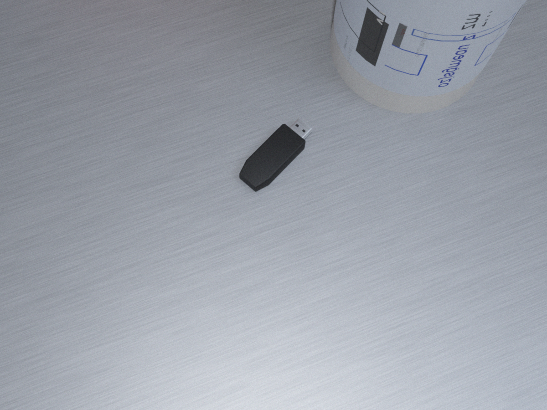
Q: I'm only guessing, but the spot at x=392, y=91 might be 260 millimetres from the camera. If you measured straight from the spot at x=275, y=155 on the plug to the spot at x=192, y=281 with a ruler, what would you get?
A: 60 millimetres
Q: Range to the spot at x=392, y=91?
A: 261 millimetres
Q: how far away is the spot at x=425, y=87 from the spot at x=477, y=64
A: 21 millimetres
